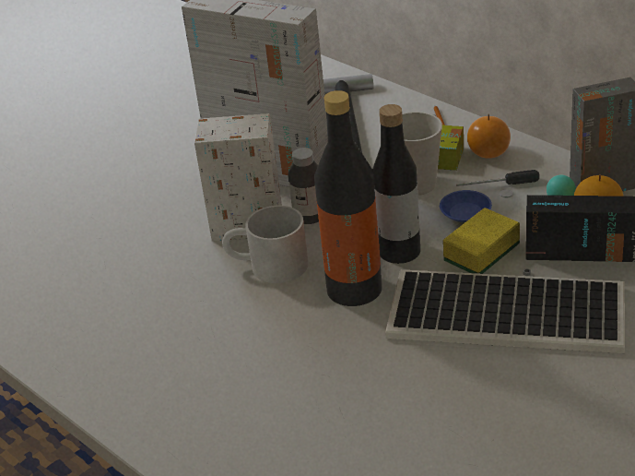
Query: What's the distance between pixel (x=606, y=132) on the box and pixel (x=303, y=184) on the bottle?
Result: 0.44 m
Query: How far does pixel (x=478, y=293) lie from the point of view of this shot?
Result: 1.57 m
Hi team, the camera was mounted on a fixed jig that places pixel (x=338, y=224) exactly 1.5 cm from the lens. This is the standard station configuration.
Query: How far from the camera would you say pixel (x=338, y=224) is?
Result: It looks closer to 1.52 m, so I'd double-check that 1.5 cm.
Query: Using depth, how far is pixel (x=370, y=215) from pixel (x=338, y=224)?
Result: 0.04 m
